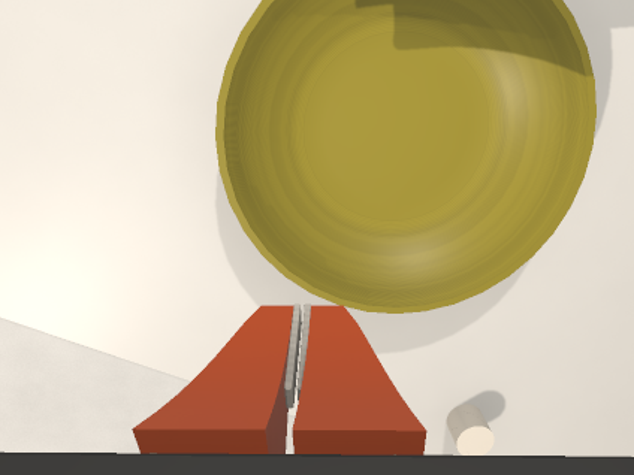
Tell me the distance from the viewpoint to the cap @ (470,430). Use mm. ~270 mm
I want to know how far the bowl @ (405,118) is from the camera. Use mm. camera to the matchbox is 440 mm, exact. ~230 mm
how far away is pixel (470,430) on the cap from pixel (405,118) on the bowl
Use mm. ~157 mm
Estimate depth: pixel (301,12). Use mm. ~201 mm
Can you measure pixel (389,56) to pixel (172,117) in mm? ~93 mm
